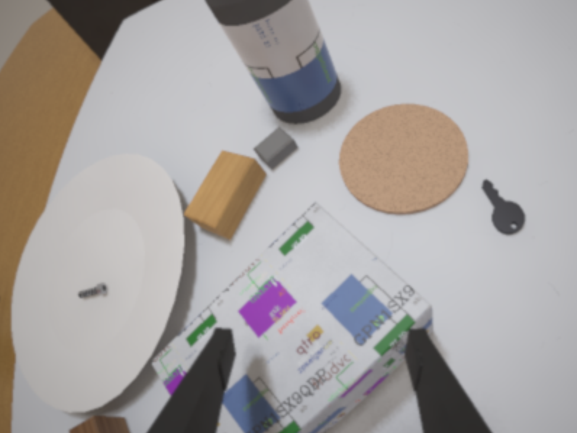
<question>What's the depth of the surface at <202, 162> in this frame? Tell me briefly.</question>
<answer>30.8 centimeters from the camera.</answer>
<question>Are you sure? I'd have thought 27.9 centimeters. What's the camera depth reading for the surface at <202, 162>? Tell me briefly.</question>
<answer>I'd say 30.8 centimeters.</answer>
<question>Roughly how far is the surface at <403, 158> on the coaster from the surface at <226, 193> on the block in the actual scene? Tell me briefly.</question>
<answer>Straight line: 11.9 centimeters.</answer>
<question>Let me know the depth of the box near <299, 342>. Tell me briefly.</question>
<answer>Looks like 14.5 centimeters.</answer>
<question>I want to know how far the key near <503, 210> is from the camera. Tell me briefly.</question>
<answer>Approximately 19.7 centimeters.</answer>
